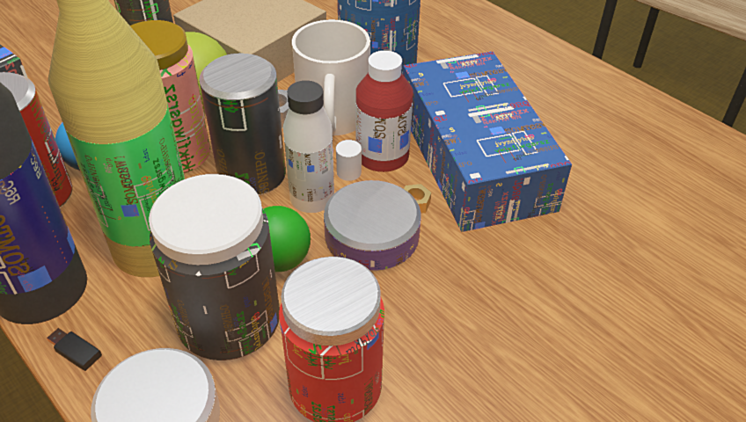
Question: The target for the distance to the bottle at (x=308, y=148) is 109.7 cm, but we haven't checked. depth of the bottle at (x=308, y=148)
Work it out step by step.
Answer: Physical span ≈ 4.0 cm
Edges: (285, 148), (332, 144)
Span in the image = √((332 - 285)² + (148 - 144)²) = 47 px
Focal length ≈ 750 px
Depth = focal length · physical span / span in the image = 750 · 4.0 / 47 = 63.8 cm
